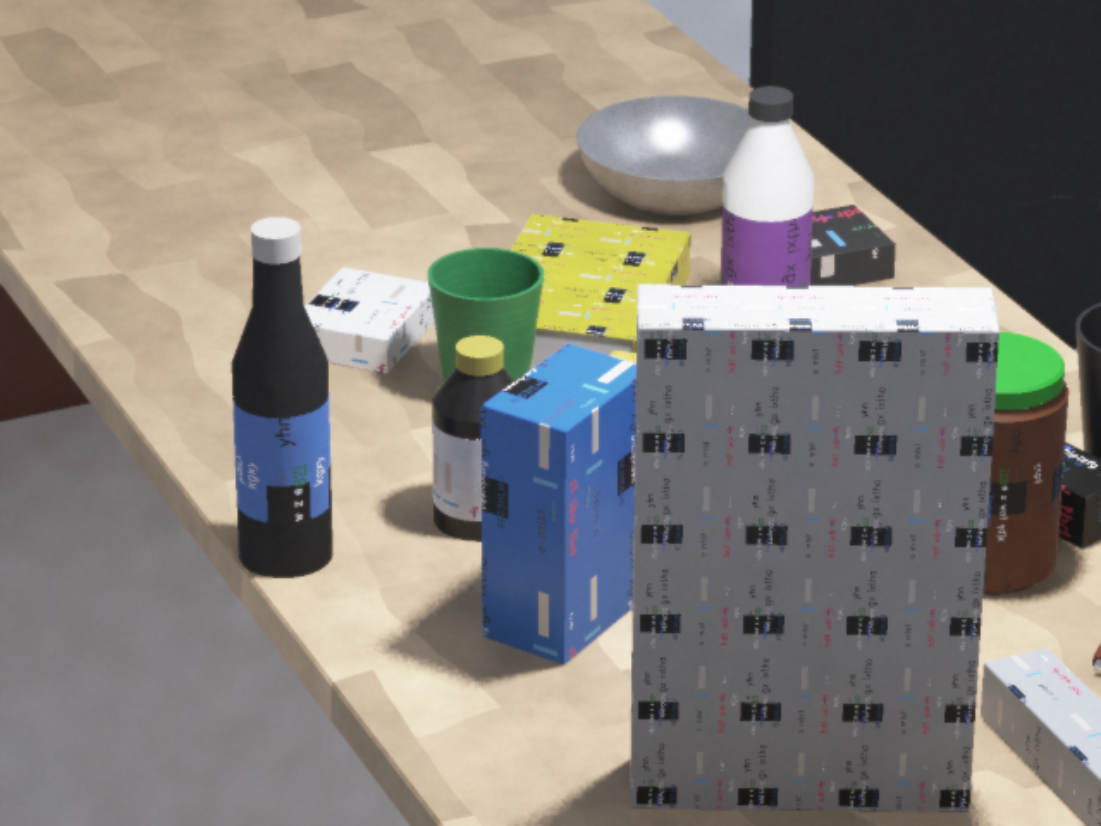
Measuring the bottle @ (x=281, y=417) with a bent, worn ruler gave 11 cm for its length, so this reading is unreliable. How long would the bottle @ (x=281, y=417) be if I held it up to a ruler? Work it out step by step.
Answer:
Distance from the camera ≈ 253.5 cm
Edge pixels: (276, 217), (285, 577)
Span in pixels = √((285 - 276)² + (577 - 217)²) = 360 px
Focal length ≈ 4090 px
Real span = distance from the camera · span in pixels / focal length = 253.5 · 360 / 4090 = 22.3 cm
